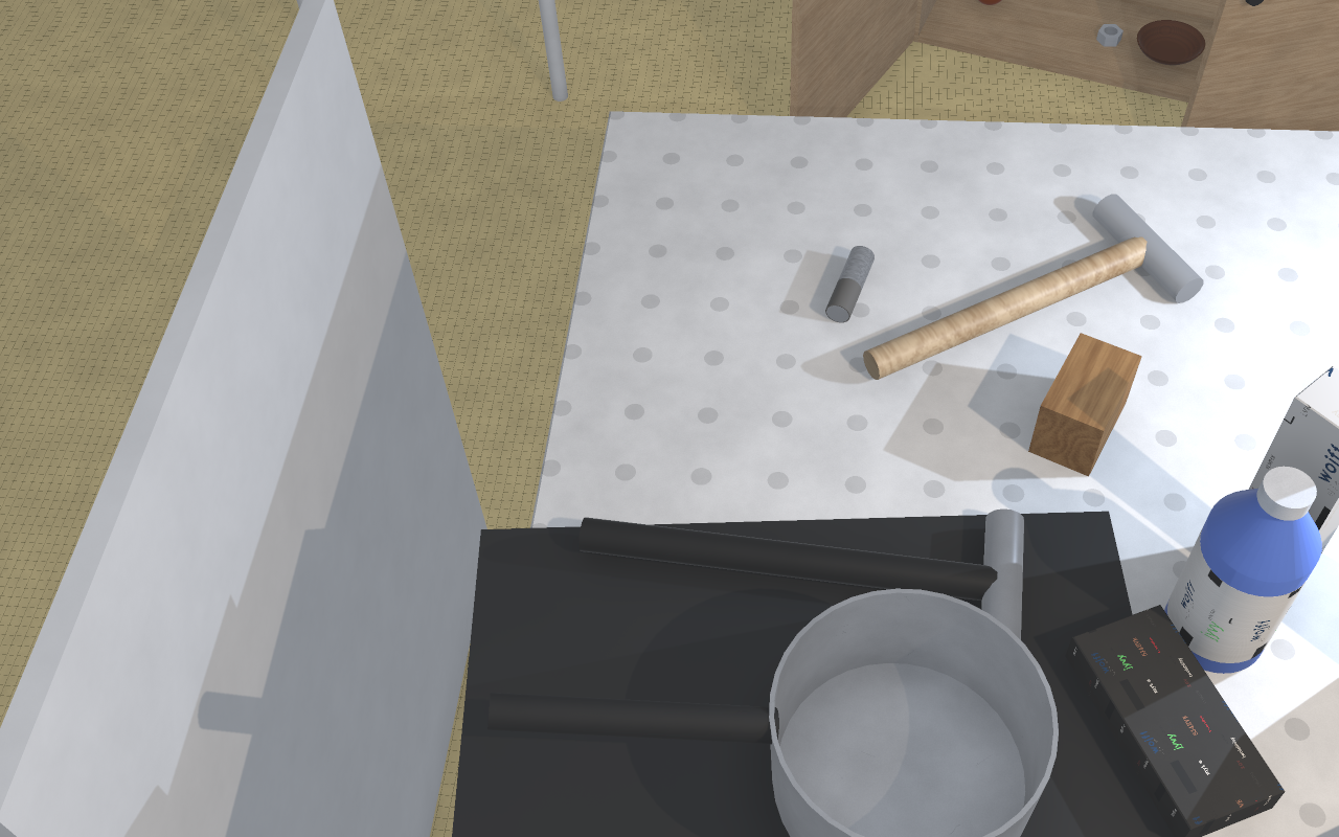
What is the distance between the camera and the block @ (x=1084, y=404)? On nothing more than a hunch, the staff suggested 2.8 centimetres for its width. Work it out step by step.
True size ~ 5.1 cm
Edges: (1052, 387), (1116, 419)
Size in the image = sqrt((1116 - 1052)**2 + (419 - 387)**2) = 72 px
Focal length ~ 1390 px
Distance from the camera = focal length * true size / size in the image = 1390 * 5.1 / 72 = 98.5 cm
